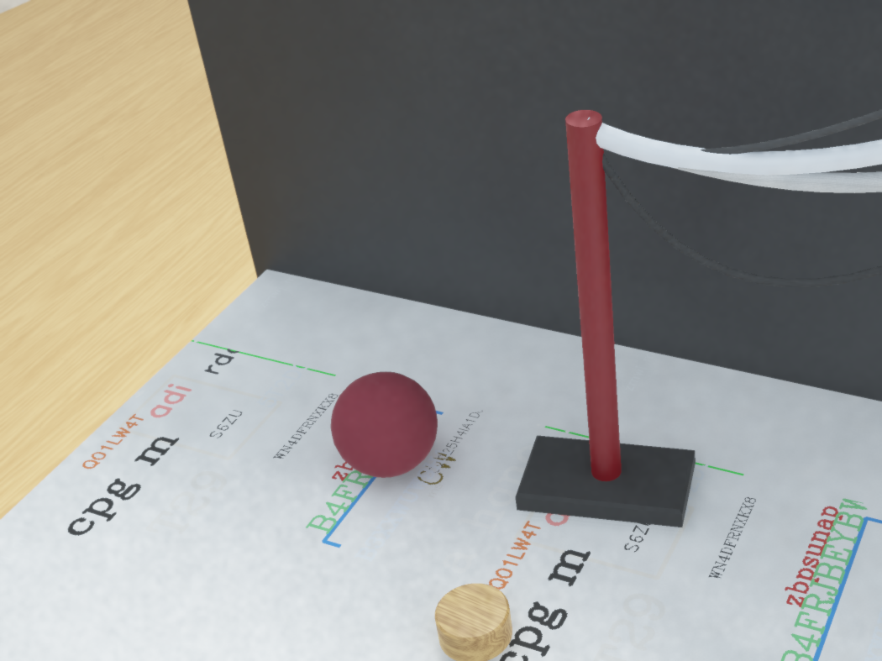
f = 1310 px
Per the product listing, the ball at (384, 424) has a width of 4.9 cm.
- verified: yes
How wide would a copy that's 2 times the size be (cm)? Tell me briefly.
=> That comes to 9.8 cm.
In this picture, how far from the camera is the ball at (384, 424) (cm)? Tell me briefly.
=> The depth is 59.9 cm.
